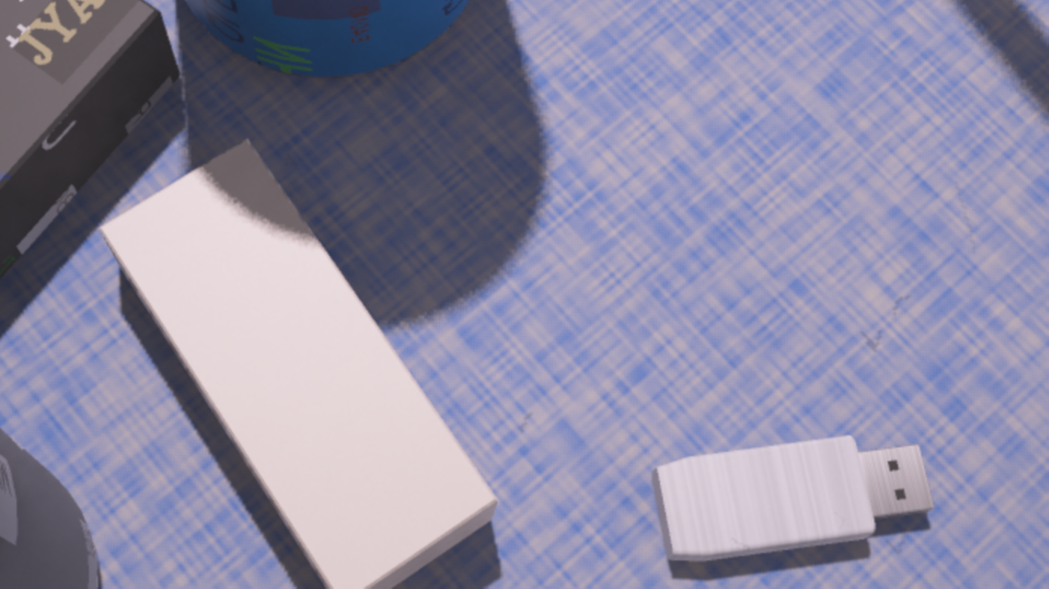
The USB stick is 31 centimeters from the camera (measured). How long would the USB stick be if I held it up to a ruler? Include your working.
Depth = 31.0 cm, as given
Endpoints: (660, 514), (925, 477)
Apparent size = √((925 − 660)² + (514 − 477)²) = 268 px
Focal length ≈ 1540 px
Physical size = depth × apparent size / focal length = 31.0 × 268 / 1540 = 5.4 cm
